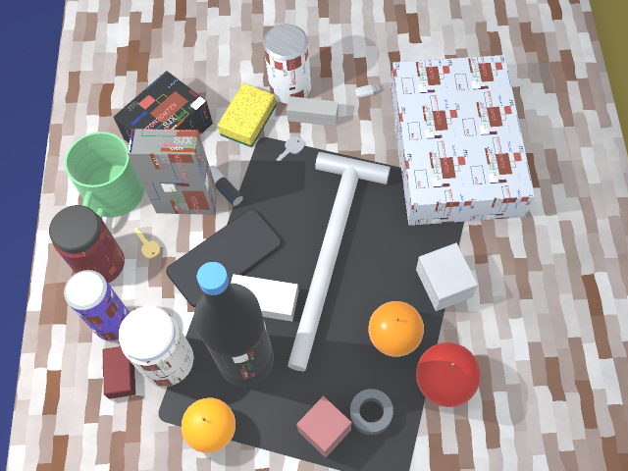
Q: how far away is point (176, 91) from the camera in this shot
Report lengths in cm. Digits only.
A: 117.4
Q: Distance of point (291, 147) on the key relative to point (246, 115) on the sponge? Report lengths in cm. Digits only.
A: 8.5
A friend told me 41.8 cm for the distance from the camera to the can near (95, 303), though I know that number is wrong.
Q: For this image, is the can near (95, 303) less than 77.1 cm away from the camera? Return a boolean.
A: false
